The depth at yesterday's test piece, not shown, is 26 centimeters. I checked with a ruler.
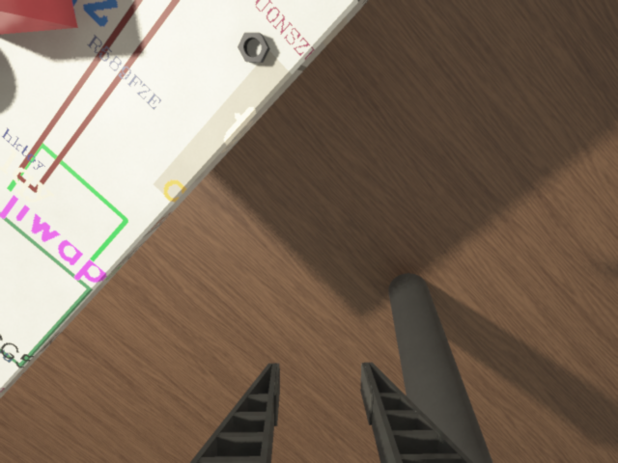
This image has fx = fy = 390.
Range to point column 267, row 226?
roughly 89.8 centimeters
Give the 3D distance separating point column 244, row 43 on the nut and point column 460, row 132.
roughly 69 centimeters
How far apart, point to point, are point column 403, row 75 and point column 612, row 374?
roughly 86.1 centimeters
